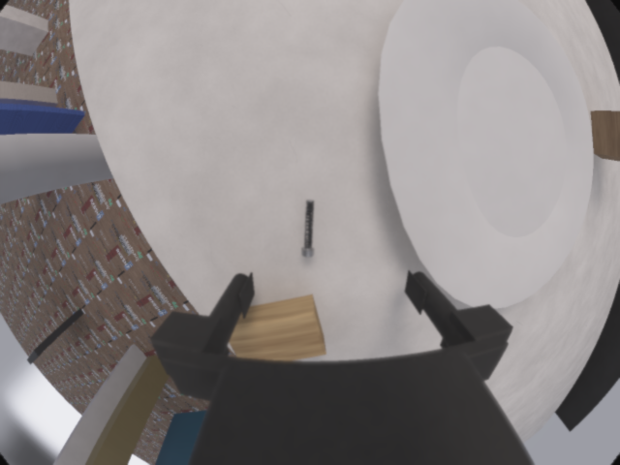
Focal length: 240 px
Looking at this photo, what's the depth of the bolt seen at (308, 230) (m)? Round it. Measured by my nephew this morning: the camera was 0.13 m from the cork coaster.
0.11
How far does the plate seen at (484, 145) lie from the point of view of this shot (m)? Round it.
0.1
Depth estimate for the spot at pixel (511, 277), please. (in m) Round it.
0.11
